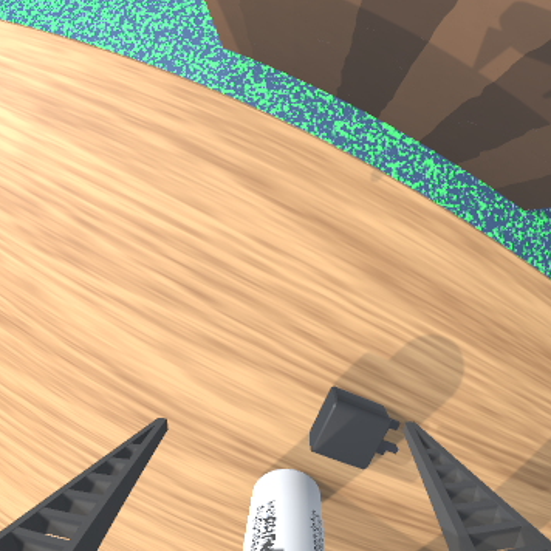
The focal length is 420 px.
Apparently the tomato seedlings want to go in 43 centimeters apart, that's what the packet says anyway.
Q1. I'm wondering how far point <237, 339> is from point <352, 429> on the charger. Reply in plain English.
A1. Taking depth into account, point <352, 429> on the charger and point <237, 339> are 10 centimeters apart.

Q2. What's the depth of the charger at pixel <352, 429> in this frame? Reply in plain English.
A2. The charger at pixel <352, 429> has a depth from the camera of 25.3 centimeters.

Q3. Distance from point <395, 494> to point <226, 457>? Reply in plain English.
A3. The 3D distance between point <226, 457> and point <395, 494> comes to 13.9 centimeters.

